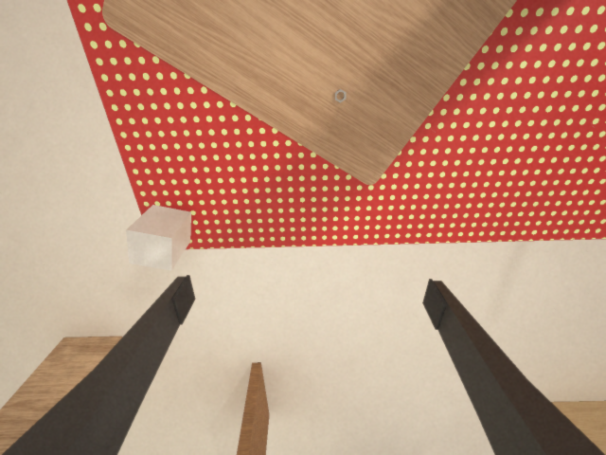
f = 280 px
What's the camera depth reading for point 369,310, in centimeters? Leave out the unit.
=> 139
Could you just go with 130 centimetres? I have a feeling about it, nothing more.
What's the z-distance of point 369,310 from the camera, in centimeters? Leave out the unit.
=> 139
